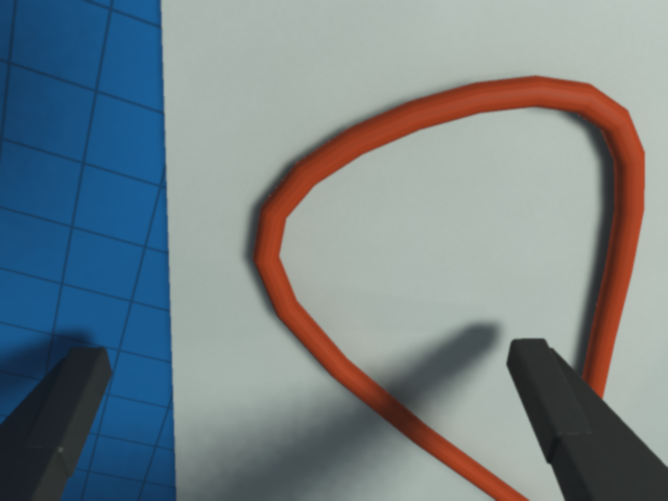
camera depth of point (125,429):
14.6 centimetres.
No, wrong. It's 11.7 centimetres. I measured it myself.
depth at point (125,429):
11.7 centimetres.
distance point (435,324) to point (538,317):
1.8 centimetres.
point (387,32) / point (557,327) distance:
6.1 centimetres.
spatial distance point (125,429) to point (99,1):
7.9 centimetres.
